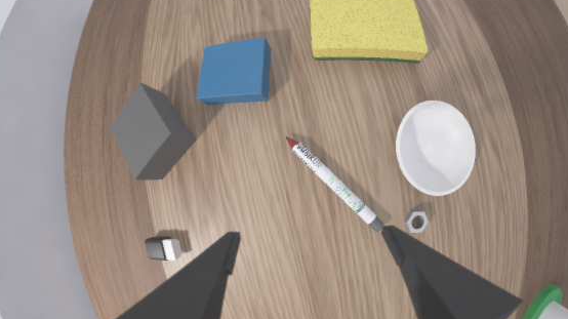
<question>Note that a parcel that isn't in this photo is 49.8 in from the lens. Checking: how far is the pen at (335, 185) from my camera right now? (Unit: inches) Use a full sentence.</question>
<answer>Relative to the camera, the pen at (335, 185) sits at a depth of 7.4 in.</answer>
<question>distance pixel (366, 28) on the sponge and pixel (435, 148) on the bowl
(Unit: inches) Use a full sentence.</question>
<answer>The distance from pixel (366, 28) on the sponge to pixel (435, 148) on the bowl is 5 in.</answer>
